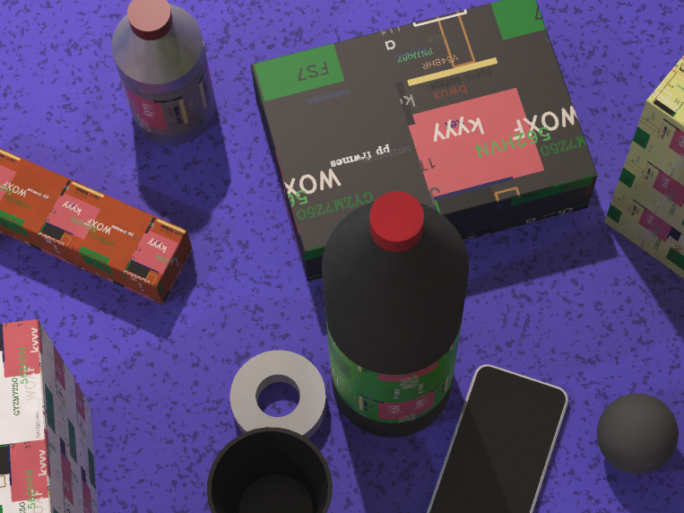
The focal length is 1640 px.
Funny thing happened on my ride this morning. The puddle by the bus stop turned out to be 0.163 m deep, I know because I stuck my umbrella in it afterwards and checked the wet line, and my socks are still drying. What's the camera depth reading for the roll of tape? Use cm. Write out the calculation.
True size ≈ 6.8 cm
Opposite edges: (231, 388), (325, 397)
Size in pixels = √((325 − 231)² + (397 − 388)²) = 94 px
Depth = focal length × true size ÷ size in pixels = 1640 × 6.8 ÷ 94 = 118.6 cm
